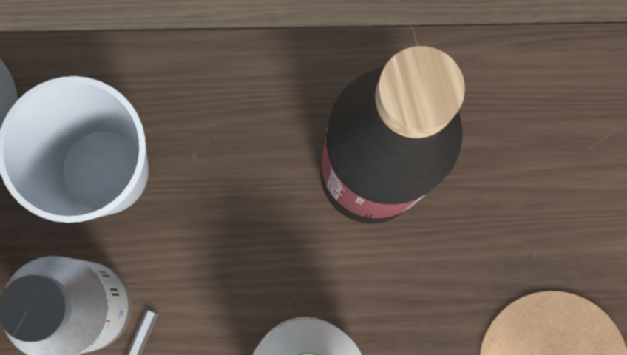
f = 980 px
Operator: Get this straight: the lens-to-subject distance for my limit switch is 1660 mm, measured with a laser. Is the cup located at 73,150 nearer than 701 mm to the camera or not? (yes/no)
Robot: yes
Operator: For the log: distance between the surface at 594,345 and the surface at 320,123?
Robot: 202 mm
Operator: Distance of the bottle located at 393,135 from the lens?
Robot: 368 mm
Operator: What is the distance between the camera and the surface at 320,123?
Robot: 576 mm
